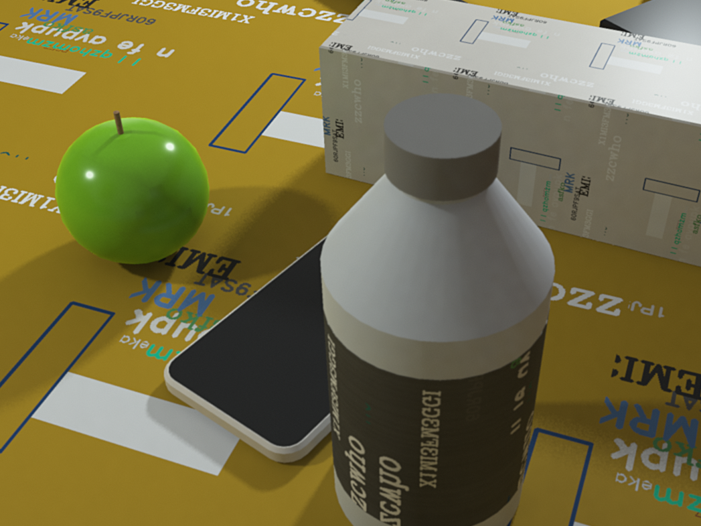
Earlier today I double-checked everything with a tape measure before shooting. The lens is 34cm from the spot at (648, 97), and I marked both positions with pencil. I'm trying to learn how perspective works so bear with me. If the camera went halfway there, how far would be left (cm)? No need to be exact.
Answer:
Going by the figure you gave, it's 17cm.
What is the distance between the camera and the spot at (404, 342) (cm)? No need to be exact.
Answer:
It's 22cm away.
